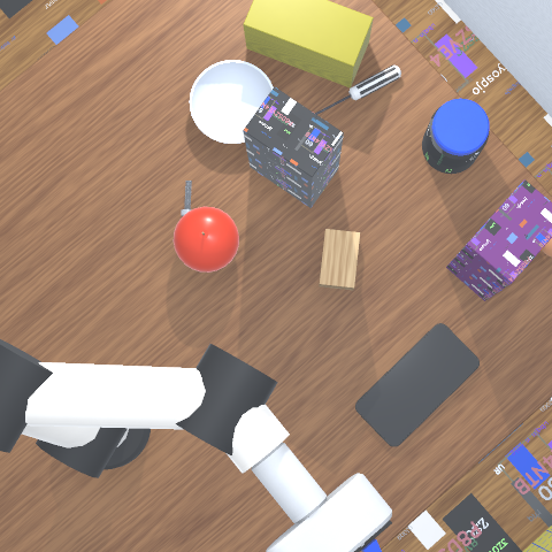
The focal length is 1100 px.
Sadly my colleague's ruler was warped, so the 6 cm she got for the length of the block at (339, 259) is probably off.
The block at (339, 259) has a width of 4 cm.
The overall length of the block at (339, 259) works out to 7 cm.
